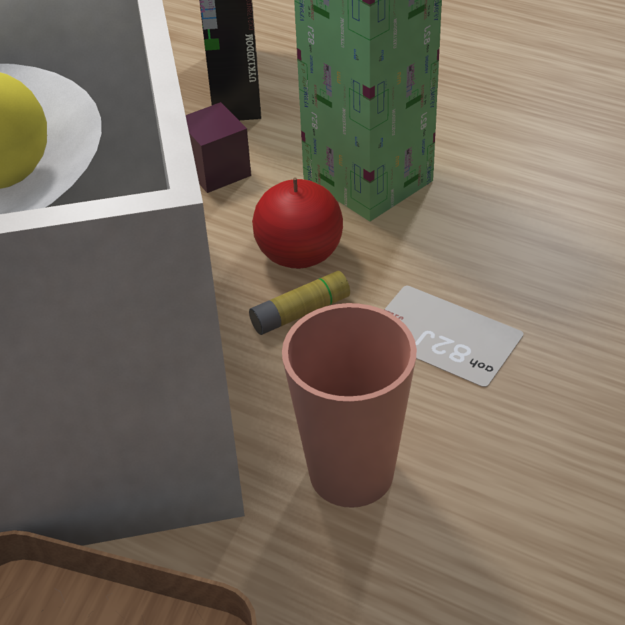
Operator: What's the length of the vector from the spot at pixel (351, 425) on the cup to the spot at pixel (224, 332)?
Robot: 183 millimeters
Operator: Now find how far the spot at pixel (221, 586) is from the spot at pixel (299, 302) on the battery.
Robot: 214 millimeters
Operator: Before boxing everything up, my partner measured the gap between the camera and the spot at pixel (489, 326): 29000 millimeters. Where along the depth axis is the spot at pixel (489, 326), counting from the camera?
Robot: About 716 millimeters, going by the photo. Is 29000 millimeters a typo?
